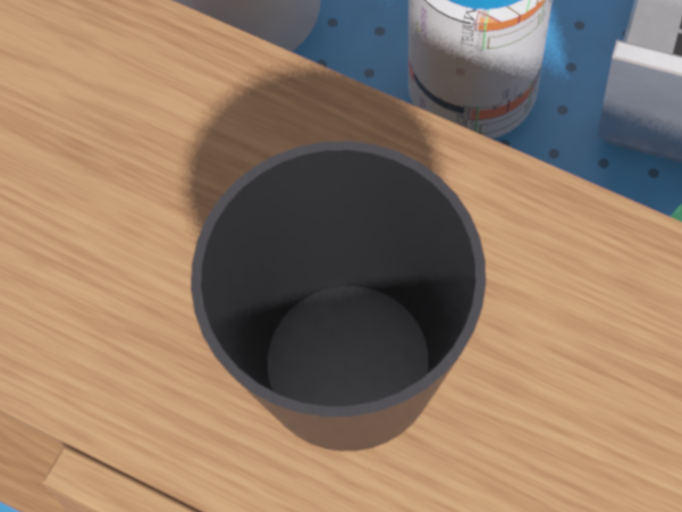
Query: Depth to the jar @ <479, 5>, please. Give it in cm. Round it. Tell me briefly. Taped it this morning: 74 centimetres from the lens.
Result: Relative to the camera, the jar @ <479, 5> sits at a depth of 74 centimetres.
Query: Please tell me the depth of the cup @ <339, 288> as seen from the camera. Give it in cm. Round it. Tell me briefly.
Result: Relative to the camera, the cup @ <339, 288> sits at a depth of 55 centimetres.
